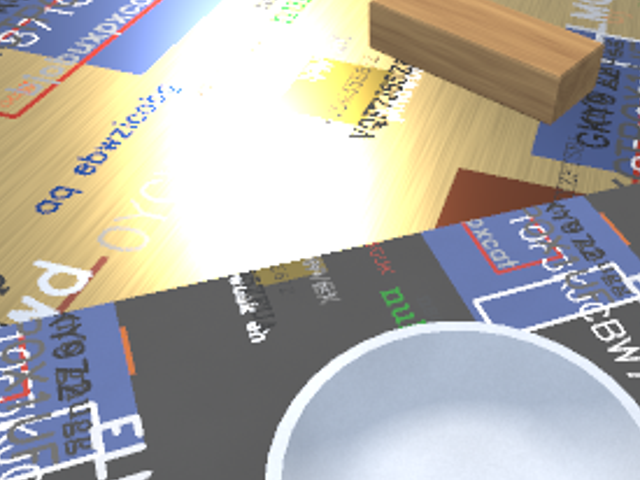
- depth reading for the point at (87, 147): 0.292 m
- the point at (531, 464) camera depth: 0.152 m
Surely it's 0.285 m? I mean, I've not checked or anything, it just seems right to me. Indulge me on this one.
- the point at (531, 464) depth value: 0.152 m
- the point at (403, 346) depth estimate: 0.163 m
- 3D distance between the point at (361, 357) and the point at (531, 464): 0.045 m
